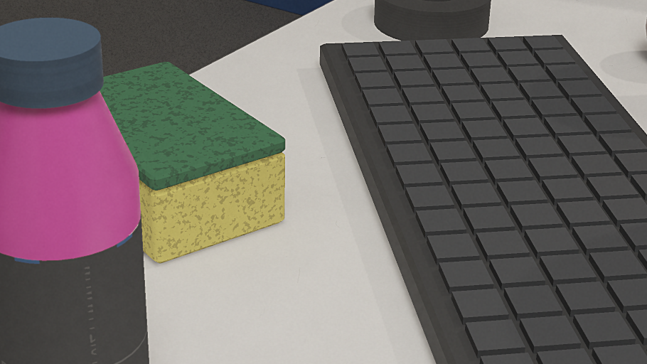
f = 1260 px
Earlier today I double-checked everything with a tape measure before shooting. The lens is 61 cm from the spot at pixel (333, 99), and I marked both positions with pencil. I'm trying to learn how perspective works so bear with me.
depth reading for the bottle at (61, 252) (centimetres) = 33
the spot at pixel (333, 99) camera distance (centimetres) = 61
